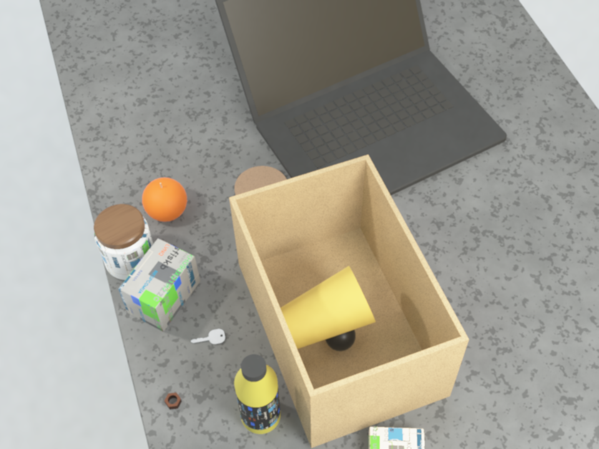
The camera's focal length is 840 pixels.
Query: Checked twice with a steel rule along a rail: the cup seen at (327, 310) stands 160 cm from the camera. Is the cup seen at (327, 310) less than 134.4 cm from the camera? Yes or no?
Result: no
